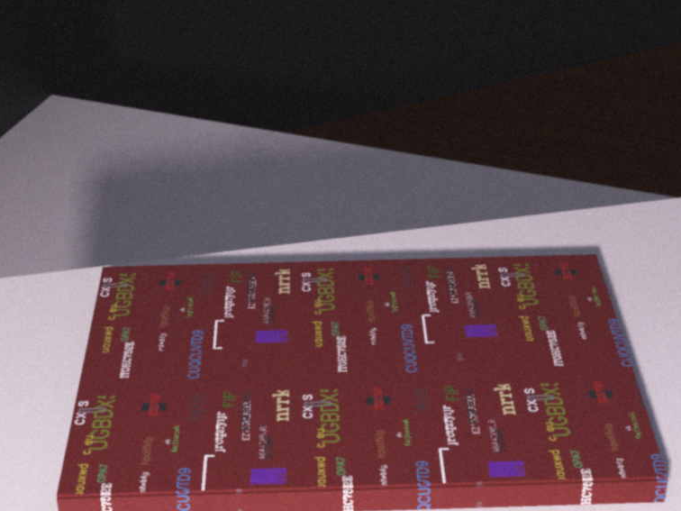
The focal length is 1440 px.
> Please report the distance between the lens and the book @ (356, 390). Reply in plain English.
About 18in.
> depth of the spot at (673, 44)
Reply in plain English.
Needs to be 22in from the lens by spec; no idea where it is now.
Maybe 117in.
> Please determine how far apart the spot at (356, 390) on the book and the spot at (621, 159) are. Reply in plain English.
roughly 85in
